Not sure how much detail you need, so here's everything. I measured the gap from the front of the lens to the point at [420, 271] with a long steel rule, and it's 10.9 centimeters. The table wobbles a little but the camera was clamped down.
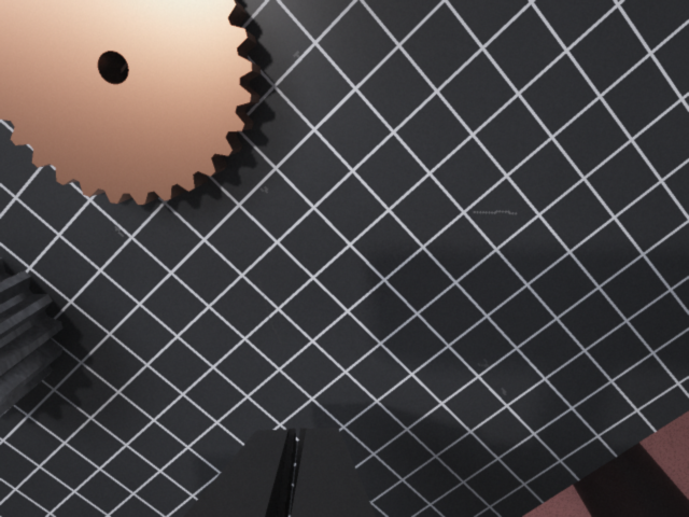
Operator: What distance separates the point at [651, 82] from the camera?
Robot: 9.5 centimeters
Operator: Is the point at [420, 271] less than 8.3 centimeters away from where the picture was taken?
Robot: Nope
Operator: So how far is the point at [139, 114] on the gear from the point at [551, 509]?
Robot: 134.9 centimeters
